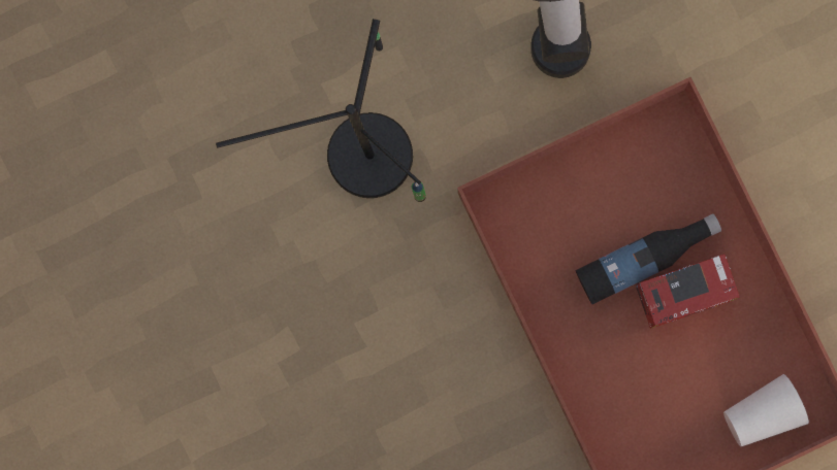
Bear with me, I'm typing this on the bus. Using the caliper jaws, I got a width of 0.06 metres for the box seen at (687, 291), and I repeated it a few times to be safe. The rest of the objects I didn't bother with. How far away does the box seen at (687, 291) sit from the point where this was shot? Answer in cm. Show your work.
True size = 6.0 cm (as stated)
Endpoints: (679, 269), (694, 312)
Size in pixels = √((694 - 679)² + (312 - 269)²) = 46 px
Focal length ≈ 1820 px
Depth = focal length · true size / size in pixels = 1820 · 6.0 / 46 = 237.4 cm
